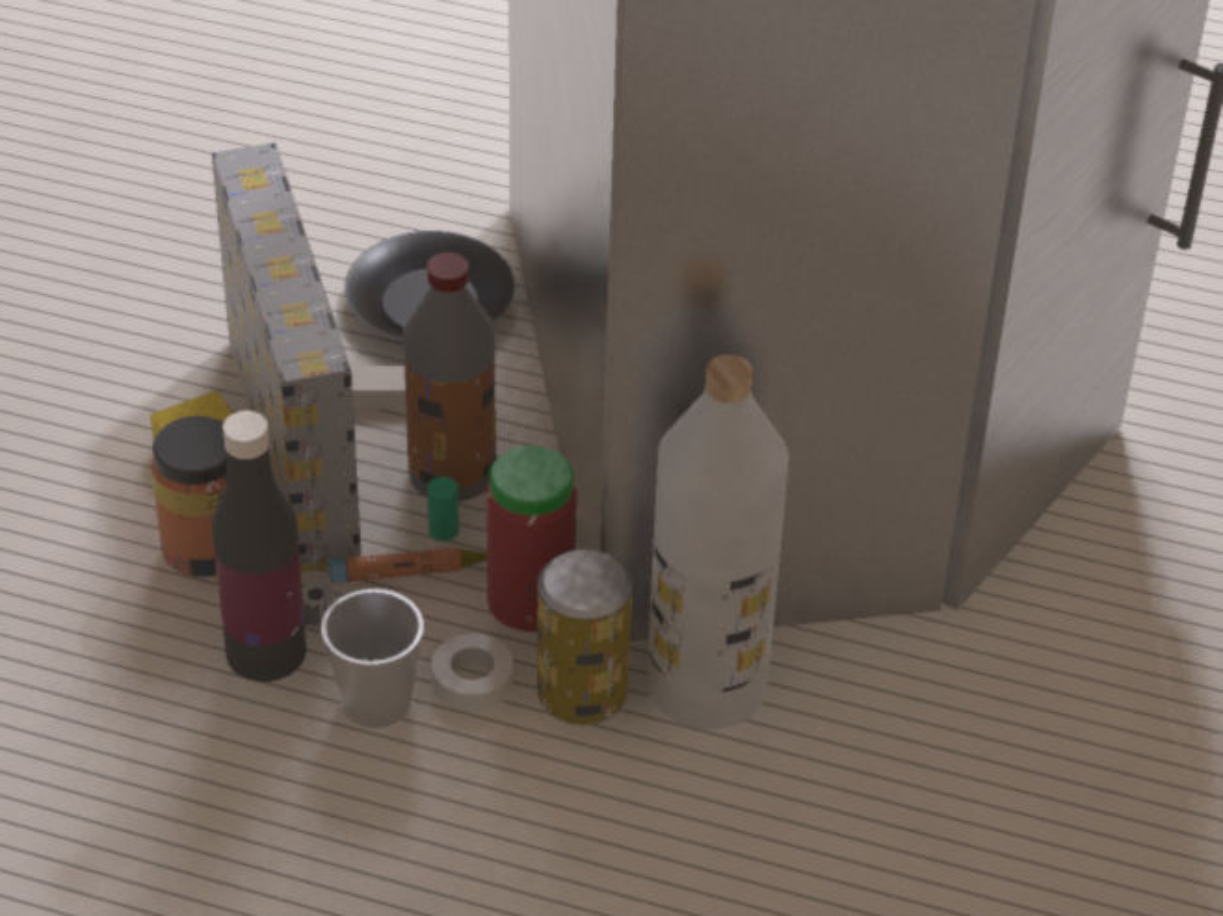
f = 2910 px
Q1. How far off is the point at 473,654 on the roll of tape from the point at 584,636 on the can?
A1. 0.4 ft

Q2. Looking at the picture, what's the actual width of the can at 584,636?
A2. 0.2 ft

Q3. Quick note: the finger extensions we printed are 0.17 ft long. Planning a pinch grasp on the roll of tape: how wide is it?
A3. 0.2 ft

